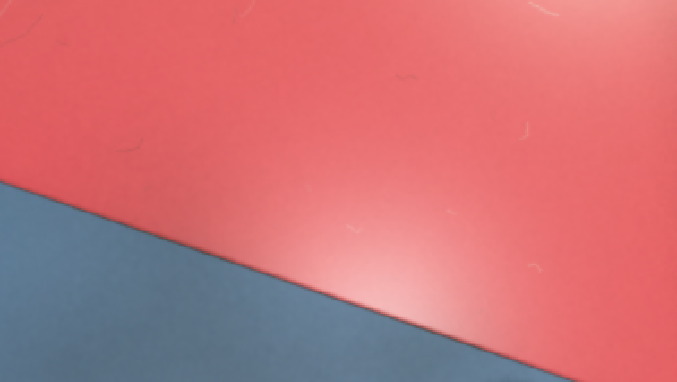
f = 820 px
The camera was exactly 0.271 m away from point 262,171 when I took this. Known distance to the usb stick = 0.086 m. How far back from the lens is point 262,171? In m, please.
0.271 m
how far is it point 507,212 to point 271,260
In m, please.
0.08 m
